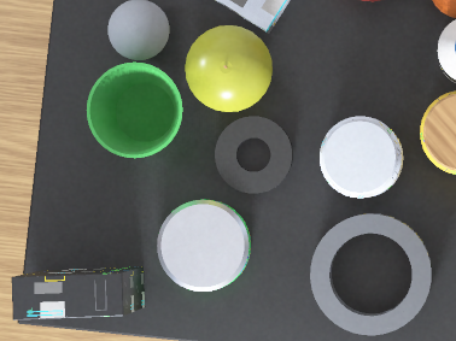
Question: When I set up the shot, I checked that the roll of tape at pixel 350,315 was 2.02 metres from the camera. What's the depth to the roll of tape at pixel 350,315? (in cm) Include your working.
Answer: Depth = 202.0 cm (given)
Answer: 202.0 cm
